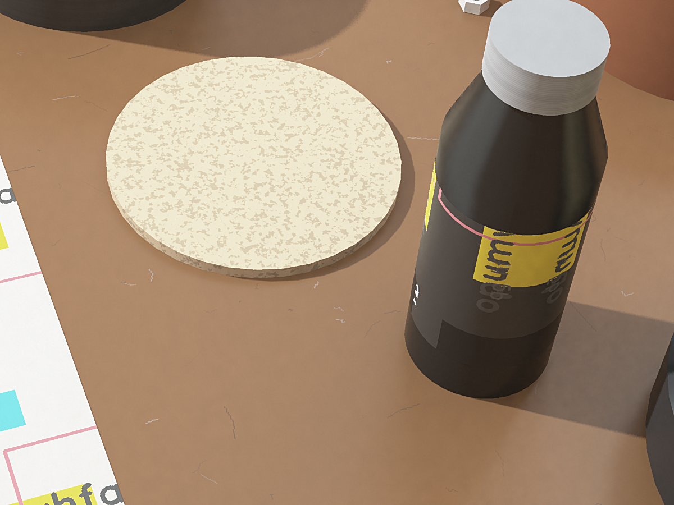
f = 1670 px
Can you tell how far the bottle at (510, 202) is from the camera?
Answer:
425 millimetres
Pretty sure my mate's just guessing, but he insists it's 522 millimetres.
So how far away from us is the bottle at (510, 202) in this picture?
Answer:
425 millimetres
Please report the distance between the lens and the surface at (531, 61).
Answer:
403 millimetres
